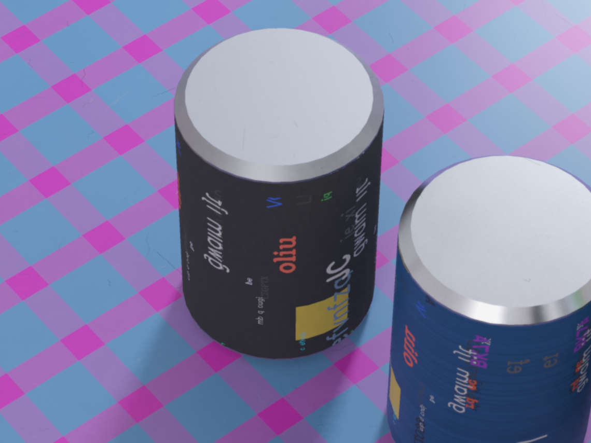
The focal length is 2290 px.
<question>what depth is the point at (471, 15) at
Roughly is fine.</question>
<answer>0.98 meters</answer>
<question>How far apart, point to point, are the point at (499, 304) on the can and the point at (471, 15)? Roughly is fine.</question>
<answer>0.27 meters</answer>
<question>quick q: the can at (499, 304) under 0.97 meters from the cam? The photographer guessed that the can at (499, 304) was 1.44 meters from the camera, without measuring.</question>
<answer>yep</answer>
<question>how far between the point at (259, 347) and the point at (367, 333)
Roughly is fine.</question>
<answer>0.05 meters</answer>
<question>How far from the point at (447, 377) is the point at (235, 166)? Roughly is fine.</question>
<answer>0.1 meters</answer>
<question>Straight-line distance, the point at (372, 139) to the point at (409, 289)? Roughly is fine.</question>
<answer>0.06 meters</answer>
